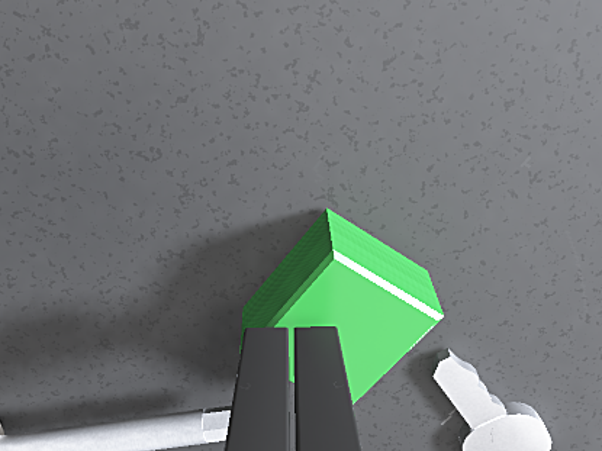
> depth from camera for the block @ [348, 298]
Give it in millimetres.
The camera is separated from the block @ [348, 298] by 112 mm.
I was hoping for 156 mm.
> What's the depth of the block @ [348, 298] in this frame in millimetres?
The camera sees the block @ [348, 298] at a depth of 112 mm.
